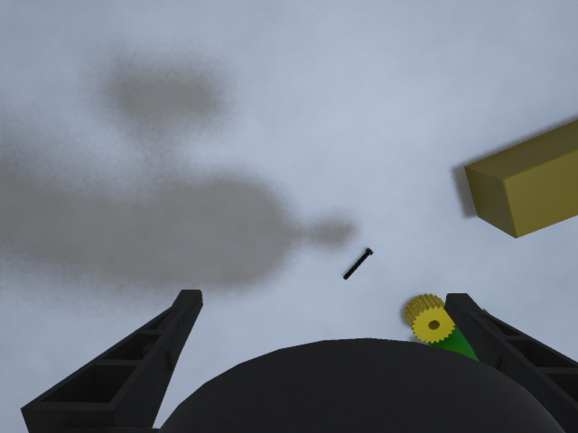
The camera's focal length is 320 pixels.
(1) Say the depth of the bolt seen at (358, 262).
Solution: 195 mm.
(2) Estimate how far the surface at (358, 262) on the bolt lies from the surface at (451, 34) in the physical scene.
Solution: 128 mm.
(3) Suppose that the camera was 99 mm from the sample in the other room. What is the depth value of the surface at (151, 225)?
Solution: 190 mm.
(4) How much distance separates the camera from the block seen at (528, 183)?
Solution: 148 mm.
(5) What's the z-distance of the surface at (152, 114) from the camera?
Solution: 170 mm.
